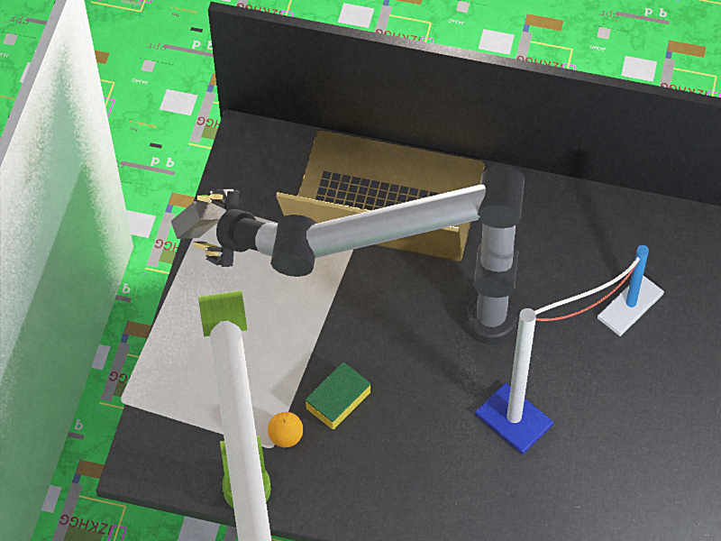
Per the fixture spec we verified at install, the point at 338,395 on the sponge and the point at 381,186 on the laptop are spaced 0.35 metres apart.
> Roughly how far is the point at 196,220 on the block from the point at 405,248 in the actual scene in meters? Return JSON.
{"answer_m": 0.35}
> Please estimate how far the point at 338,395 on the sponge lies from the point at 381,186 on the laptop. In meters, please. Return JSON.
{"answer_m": 0.35}
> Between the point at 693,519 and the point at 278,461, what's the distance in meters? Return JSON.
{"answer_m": 0.55}
